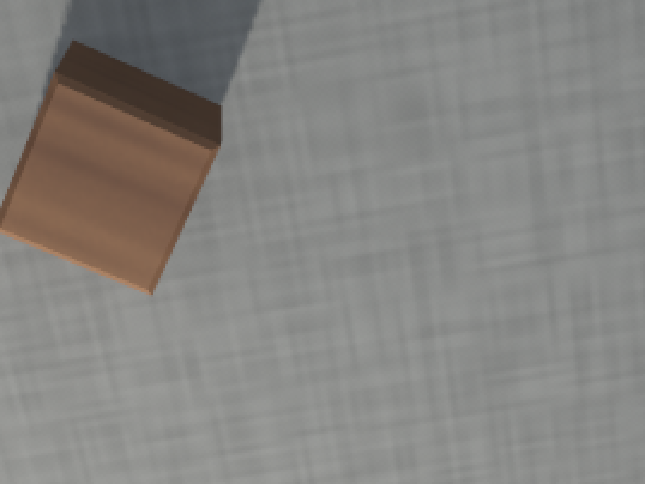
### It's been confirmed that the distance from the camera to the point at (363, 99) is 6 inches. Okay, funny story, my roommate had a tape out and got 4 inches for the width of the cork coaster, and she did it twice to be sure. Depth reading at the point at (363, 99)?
6 inches

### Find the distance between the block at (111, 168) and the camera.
5 inches

